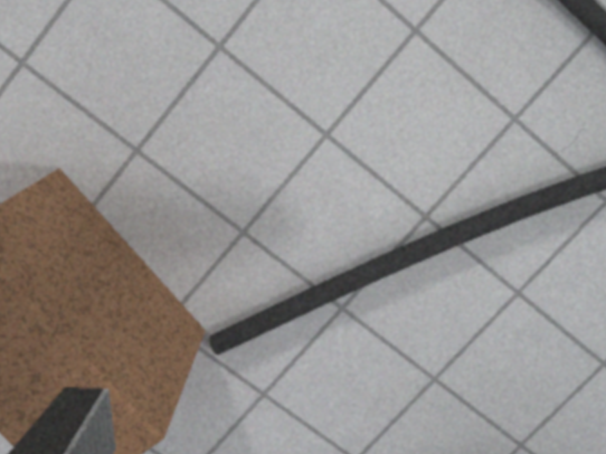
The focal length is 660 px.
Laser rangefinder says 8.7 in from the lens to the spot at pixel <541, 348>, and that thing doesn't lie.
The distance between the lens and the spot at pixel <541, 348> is 8.7 in.
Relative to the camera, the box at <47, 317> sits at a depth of 6.3 in.
